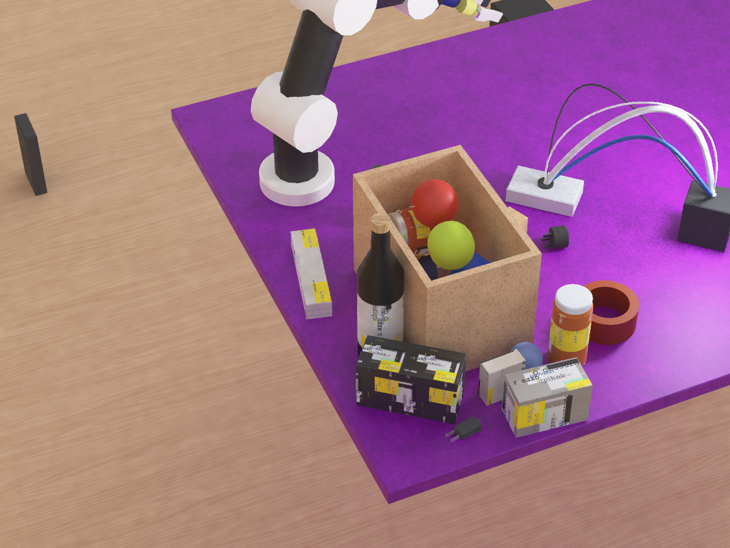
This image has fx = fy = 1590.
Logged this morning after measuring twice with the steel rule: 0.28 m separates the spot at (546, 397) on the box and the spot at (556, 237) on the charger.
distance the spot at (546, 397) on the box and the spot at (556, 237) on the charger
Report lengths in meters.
0.28 m

